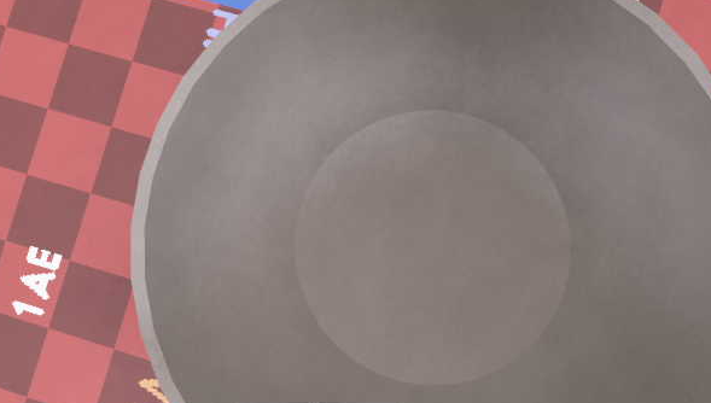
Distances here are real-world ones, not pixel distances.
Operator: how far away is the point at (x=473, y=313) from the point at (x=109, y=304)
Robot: approximately 9.7 centimeters
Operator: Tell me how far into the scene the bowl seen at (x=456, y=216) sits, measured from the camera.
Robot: approximately 20.2 centimeters
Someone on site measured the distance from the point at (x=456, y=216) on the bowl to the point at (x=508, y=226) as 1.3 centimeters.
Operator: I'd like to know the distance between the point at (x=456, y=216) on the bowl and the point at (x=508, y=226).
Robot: 1.3 centimeters
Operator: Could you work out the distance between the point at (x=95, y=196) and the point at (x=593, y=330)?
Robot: approximately 13 centimeters
